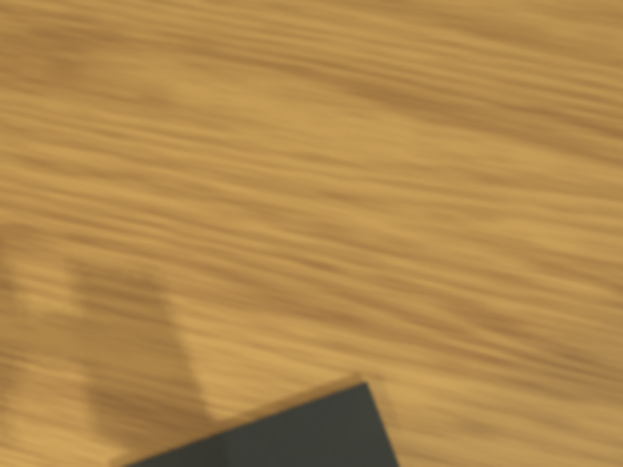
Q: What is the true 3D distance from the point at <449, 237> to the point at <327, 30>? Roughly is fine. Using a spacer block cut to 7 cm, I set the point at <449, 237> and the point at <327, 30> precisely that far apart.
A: 7 cm
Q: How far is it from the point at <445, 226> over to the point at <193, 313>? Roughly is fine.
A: about 7 cm
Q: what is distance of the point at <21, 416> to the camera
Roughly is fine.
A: about 21 cm
